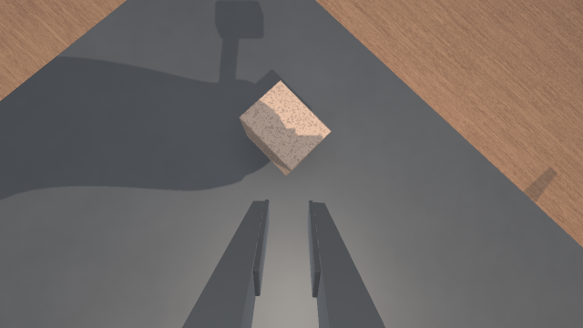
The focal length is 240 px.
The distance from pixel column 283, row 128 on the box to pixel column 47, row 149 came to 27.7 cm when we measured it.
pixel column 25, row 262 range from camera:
26 cm
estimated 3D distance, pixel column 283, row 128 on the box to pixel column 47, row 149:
27.7 cm
